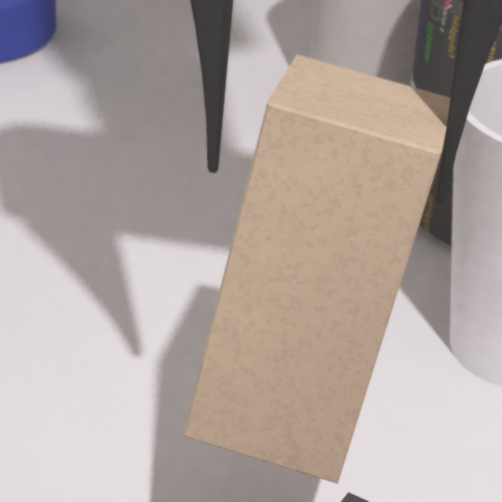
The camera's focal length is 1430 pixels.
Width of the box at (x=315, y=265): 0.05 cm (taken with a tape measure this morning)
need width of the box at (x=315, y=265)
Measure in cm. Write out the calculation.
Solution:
0.05 cm can't be right, so I'll go by the picture.
Depth ≈ 38.4 cm
Opposite edges: (231, 241), (397, 292)
Size in pixels = √((397 - 231)² + (292 - 241)²) = 174 px
Real size = depth × size in pixels / focal length = 38.4 × 174 / 1430 = 4.7 cm
